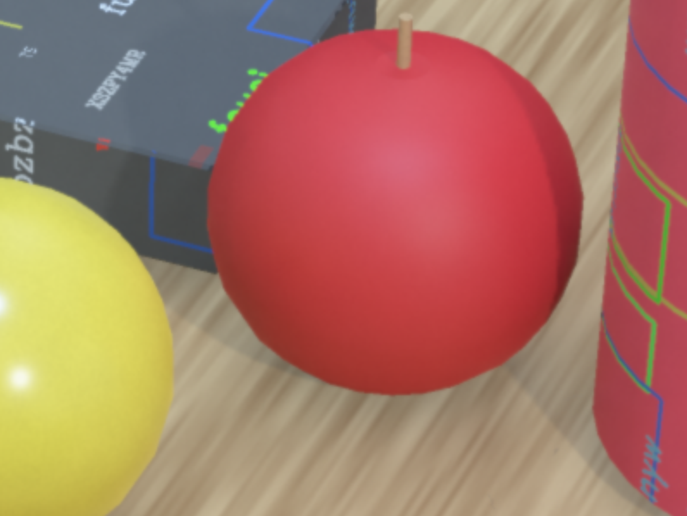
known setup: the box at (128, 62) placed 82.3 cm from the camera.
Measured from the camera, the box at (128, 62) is 82.3 cm away.
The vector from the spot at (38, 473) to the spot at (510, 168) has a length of 10.7 cm.
